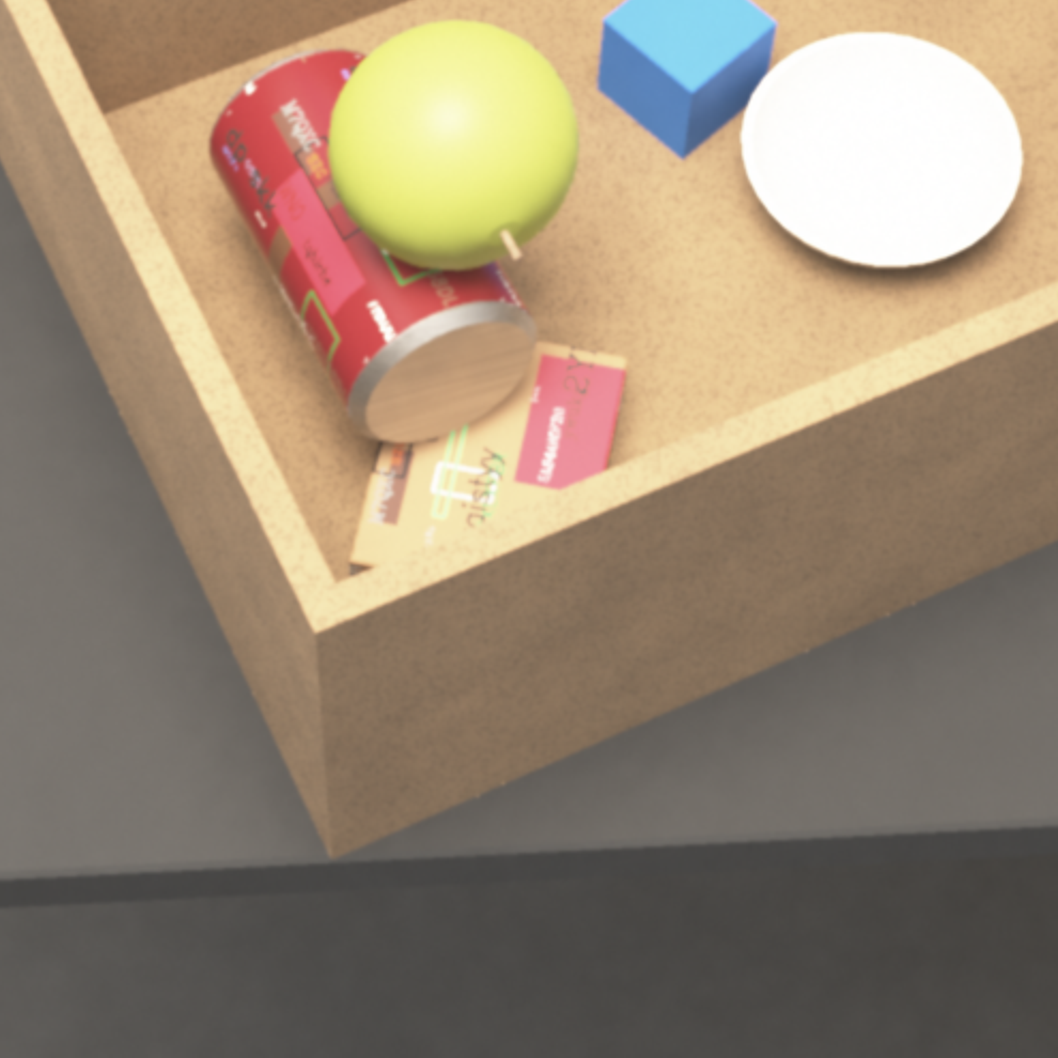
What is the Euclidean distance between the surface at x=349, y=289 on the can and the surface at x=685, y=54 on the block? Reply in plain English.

My estimate is 171 mm.

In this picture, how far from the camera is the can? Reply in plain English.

Looks like 918 mm.

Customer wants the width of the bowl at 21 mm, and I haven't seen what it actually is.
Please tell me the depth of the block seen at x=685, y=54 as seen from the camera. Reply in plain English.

The depth is 1017 mm.

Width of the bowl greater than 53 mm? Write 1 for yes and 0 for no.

1

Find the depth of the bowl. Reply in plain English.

1045 mm.

